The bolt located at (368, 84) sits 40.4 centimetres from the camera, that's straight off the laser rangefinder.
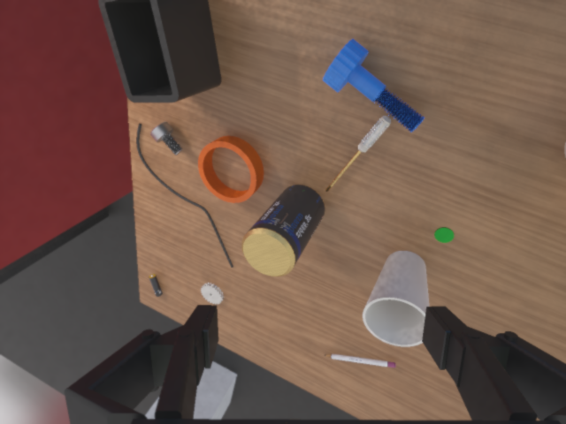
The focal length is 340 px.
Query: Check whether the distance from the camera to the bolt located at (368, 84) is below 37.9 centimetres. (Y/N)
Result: N
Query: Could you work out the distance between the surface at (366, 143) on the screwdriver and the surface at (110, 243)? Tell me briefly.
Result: 257.9 centimetres
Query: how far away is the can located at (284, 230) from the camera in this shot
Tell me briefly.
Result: Depth: 44.5 centimetres.
